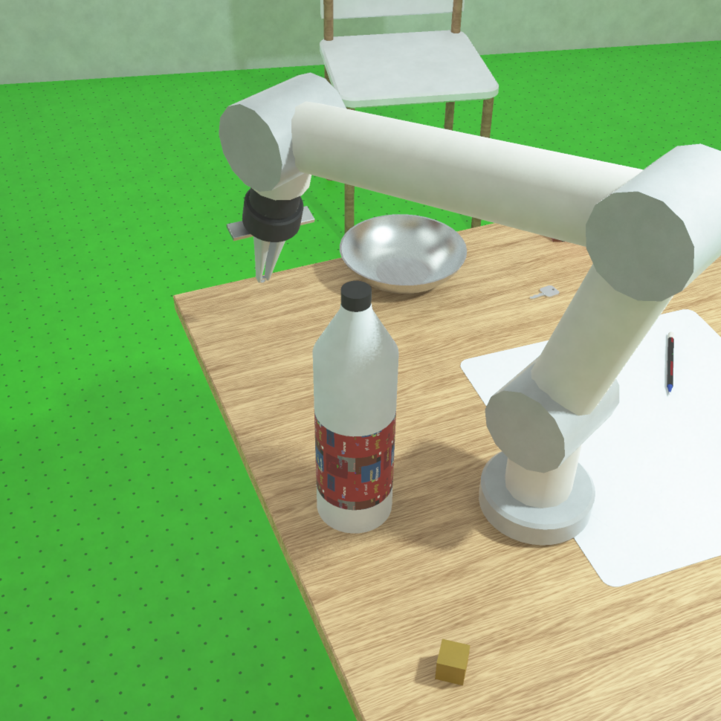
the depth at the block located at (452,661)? 95.2 centimetres
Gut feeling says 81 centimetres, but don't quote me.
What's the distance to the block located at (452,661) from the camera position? 95.2 centimetres
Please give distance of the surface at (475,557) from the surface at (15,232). 220.9 centimetres
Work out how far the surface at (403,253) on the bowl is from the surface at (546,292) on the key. 23.4 centimetres
